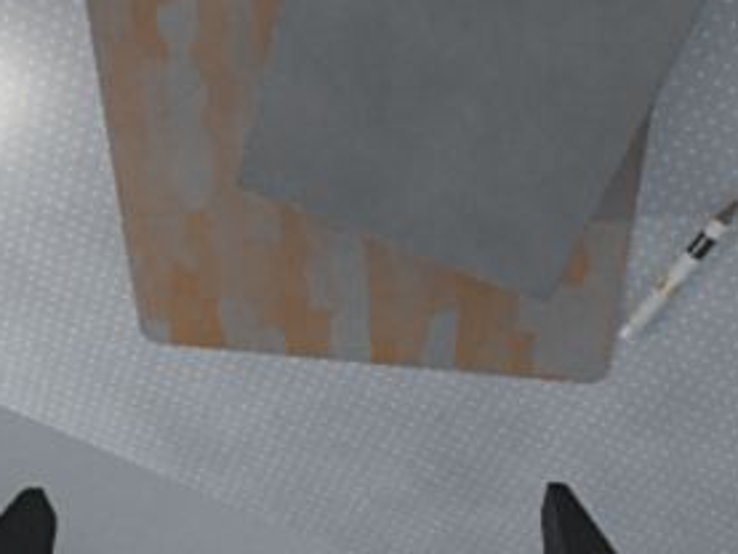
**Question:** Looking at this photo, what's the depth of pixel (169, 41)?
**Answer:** approximately 49.5 centimetres

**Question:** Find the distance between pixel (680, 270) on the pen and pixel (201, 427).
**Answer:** approximately 33 centimetres

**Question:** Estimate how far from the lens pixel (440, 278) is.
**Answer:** approximately 53.5 centimetres

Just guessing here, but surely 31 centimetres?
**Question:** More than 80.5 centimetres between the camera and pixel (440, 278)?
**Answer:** no

